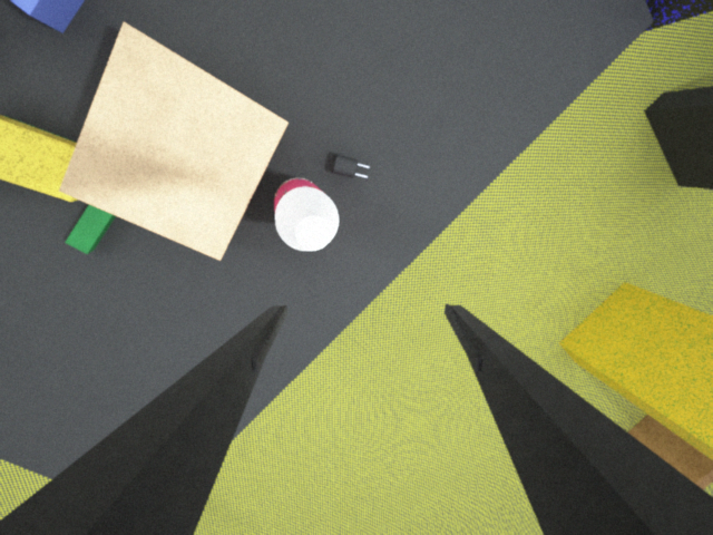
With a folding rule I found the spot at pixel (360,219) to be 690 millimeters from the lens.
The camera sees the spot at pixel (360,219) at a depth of 690 millimeters.
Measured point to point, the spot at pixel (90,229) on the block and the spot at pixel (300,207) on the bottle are 378 millimeters apart.
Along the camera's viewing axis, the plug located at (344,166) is 619 millimeters out.
